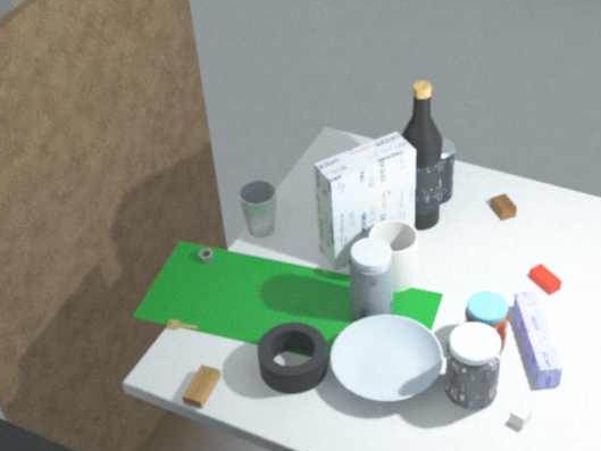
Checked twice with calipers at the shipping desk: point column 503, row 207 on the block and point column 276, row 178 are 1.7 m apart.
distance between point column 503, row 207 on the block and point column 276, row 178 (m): 1.7
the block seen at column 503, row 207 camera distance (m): 2.35
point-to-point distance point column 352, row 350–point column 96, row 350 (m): 0.88
